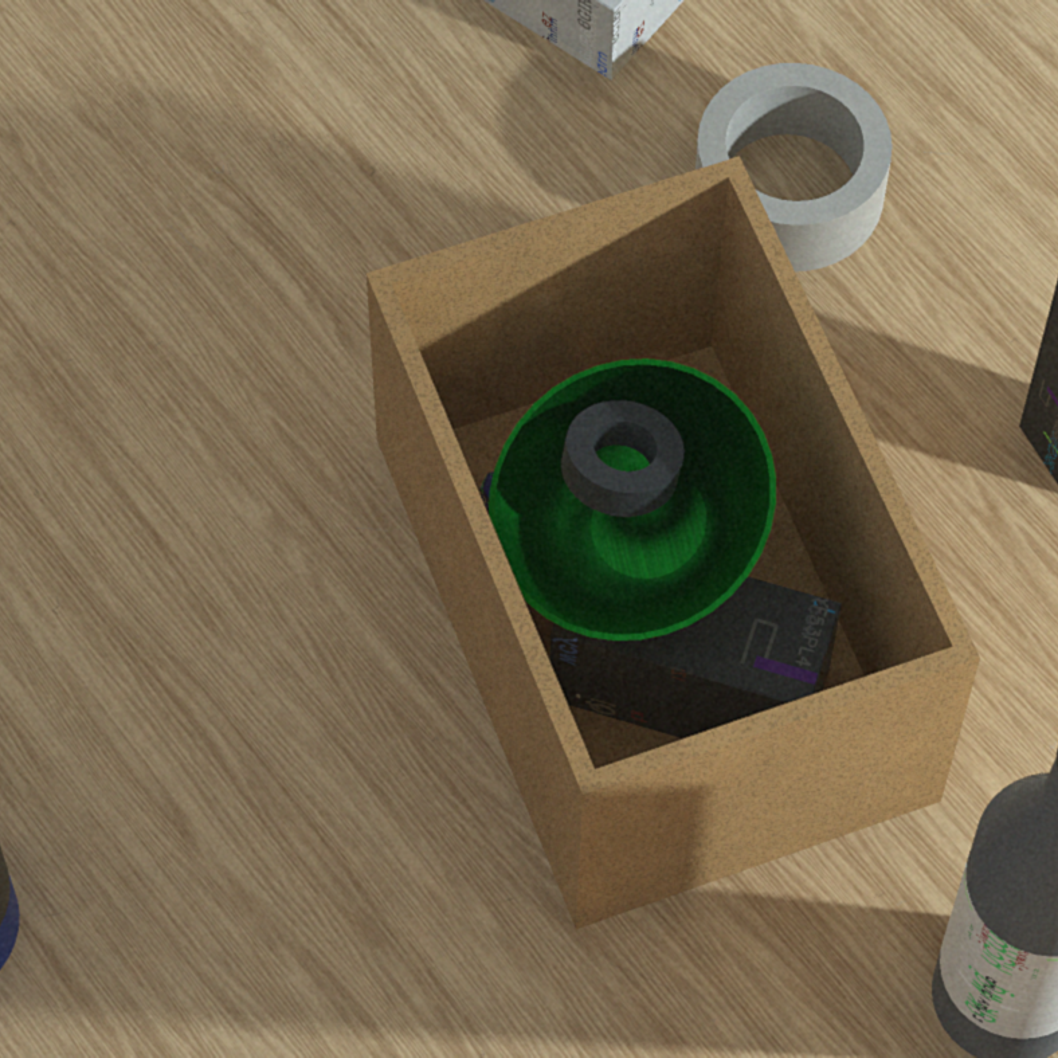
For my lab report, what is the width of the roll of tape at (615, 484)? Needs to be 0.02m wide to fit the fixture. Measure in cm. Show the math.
Depth ≈ 176.1 cm
Edge pixels: (566, 444), (678, 472)
Span in the image = sqrt((678 - 566)^2 + (472 - 444)^2) = 115 px
Focal length ≈ 3570 px
Actual span = depth * span in the image / focal length = 176.1 * 115 / 3570 = 5.7 cm
